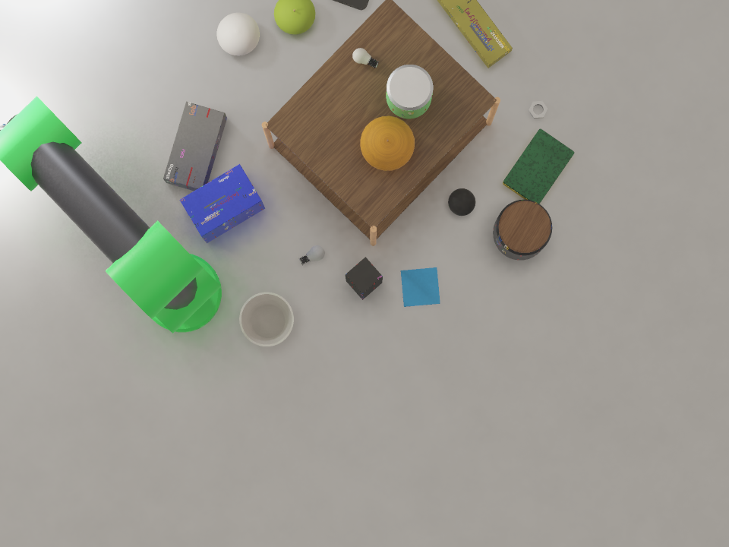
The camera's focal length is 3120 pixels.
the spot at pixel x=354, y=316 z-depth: 485 cm
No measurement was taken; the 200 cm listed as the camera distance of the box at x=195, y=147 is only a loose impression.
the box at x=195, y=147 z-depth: 479 cm
